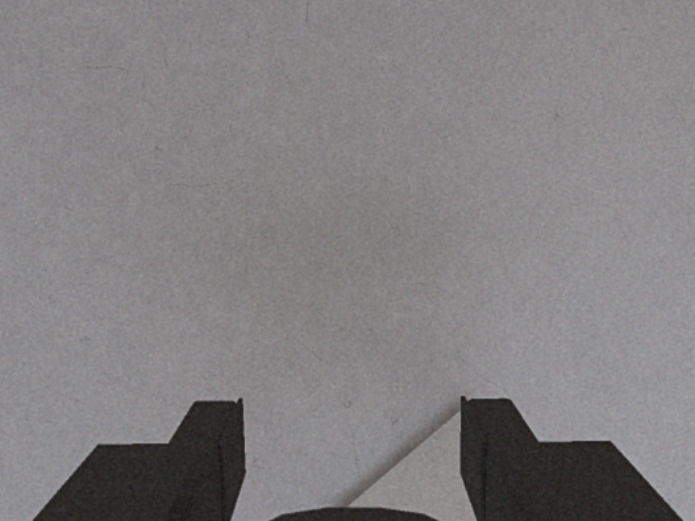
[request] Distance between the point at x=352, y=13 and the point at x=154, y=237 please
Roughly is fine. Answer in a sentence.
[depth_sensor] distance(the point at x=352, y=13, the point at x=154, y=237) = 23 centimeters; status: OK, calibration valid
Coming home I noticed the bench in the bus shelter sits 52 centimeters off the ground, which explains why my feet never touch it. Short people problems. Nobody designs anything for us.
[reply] A string stretched from the point at x=352, y=13 to the point at x=154, y=237 would measure 23 centimeters.
